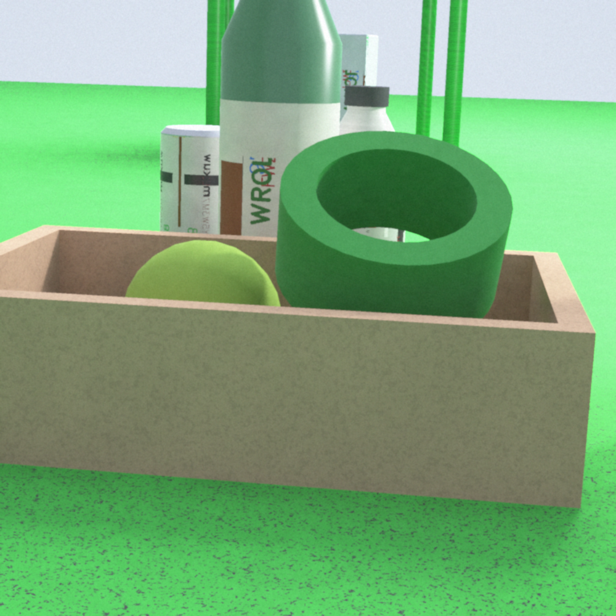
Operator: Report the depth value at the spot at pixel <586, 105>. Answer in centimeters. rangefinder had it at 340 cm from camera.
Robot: 340 cm
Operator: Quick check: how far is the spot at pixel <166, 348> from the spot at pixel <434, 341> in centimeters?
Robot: approximately 8.2 cm
